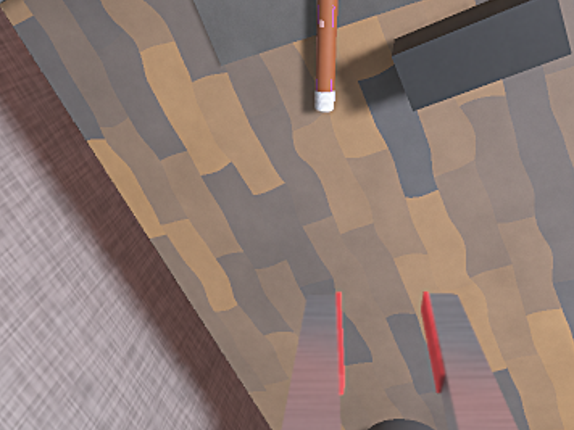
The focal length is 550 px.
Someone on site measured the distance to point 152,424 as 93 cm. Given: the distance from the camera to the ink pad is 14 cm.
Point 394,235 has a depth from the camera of 55 cm.
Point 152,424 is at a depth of 93 cm.
